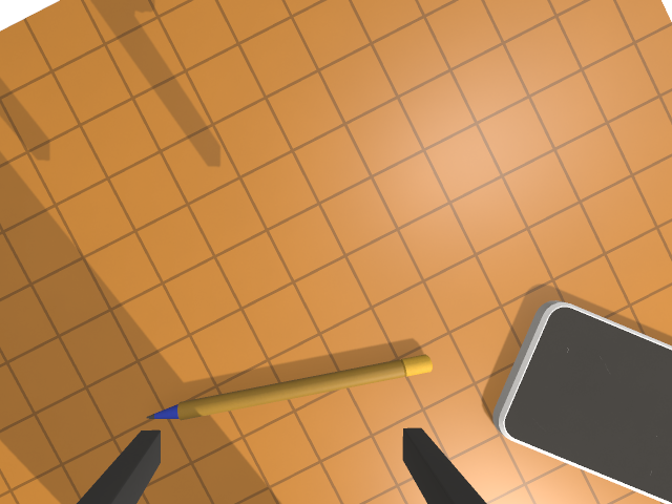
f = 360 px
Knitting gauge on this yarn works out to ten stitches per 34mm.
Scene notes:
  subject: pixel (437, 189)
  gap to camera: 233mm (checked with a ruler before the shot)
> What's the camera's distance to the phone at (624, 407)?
about 240mm
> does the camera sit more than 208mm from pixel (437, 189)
yes
